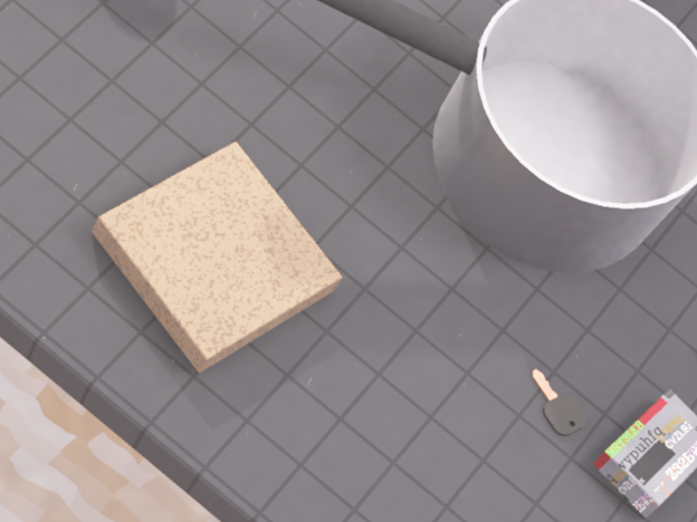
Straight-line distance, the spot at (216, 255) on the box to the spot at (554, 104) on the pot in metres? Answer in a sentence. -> My estimate is 0.29 m.
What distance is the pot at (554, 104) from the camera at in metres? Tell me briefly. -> Estimated at 1.63 m.
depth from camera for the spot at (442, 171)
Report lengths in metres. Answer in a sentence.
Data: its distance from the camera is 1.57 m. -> That's 1.57 m.
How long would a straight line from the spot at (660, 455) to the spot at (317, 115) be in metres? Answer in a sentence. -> It comes to 0.32 m.
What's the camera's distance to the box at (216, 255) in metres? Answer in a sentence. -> The camera is 1.48 m from the box at (216, 255).
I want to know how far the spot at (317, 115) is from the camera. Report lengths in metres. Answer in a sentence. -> The camera is 1.57 m from the spot at (317, 115).
